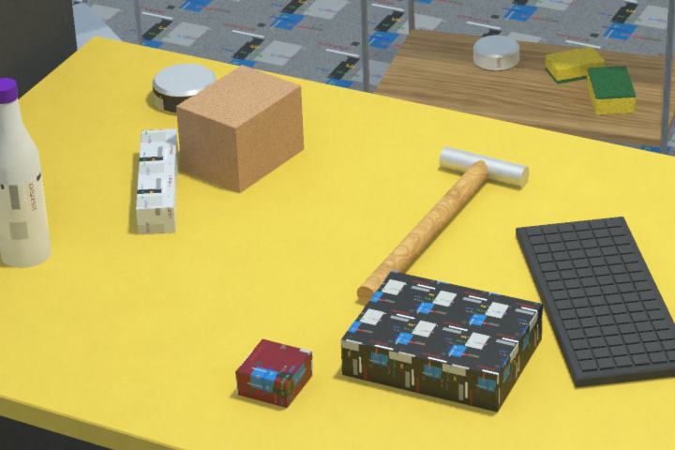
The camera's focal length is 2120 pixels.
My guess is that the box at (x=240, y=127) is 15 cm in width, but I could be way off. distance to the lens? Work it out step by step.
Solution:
Real span ~ 17.6 cm
Edge pixels: (181, 166), (300, 91)
Apparent span = sqrt((300 - 181)**2 + (166 - 91)**2) = 141 px
Distance from the camera = focal length * real span / apparent span = 2120 * 17.6 / 141 = 264.6 cm
